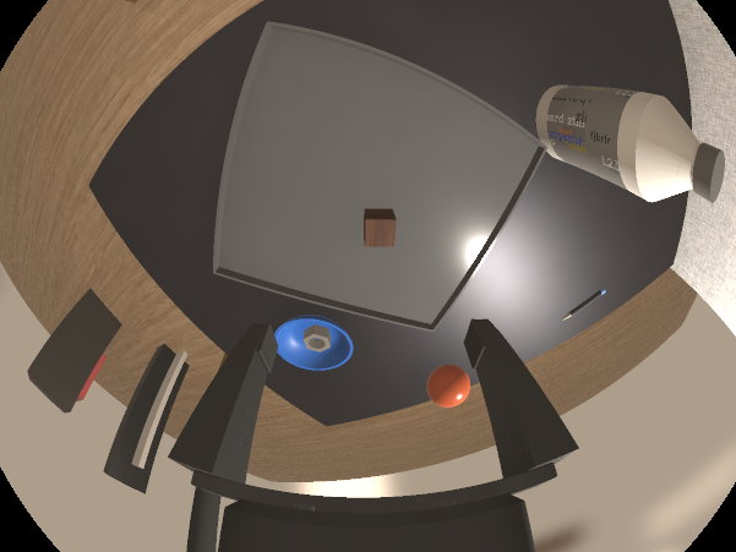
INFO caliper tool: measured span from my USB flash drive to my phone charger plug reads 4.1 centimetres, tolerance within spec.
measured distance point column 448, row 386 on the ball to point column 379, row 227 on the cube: 21 centimetres
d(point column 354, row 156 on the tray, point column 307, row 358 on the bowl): 21.4 centimetres
